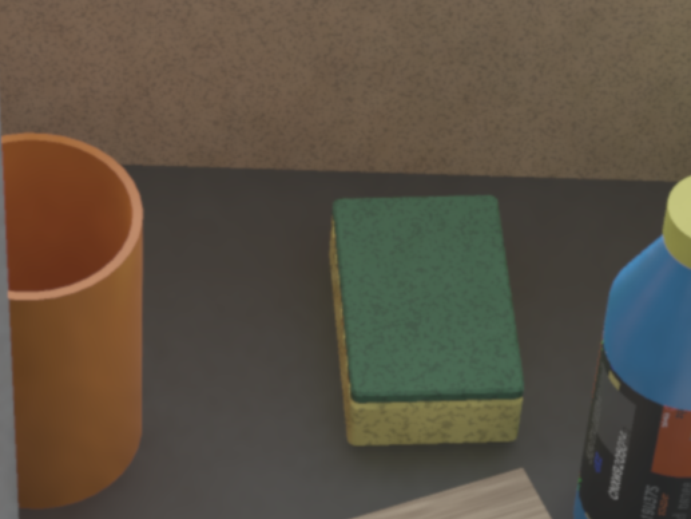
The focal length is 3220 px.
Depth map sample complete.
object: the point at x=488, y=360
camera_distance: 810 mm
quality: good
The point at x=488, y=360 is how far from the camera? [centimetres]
Depth: 81 centimeters.
